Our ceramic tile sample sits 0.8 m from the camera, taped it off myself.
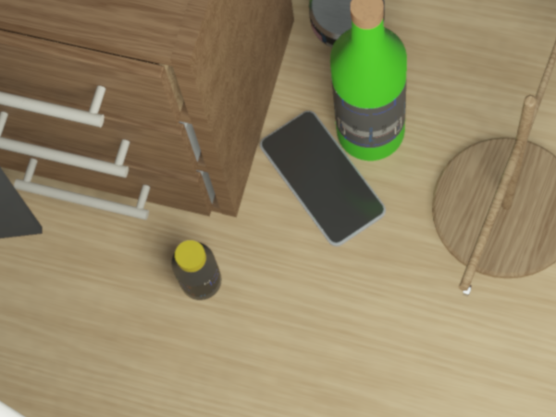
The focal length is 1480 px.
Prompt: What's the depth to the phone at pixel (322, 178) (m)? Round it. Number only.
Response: 1.6

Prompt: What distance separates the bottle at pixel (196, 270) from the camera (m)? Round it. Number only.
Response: 1.5

